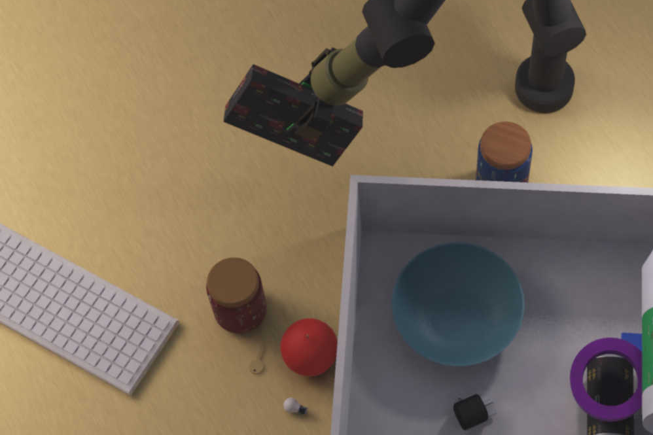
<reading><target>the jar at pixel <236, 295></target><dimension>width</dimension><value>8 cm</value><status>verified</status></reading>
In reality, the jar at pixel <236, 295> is 8 cm wide.
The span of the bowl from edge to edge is 20 cm.
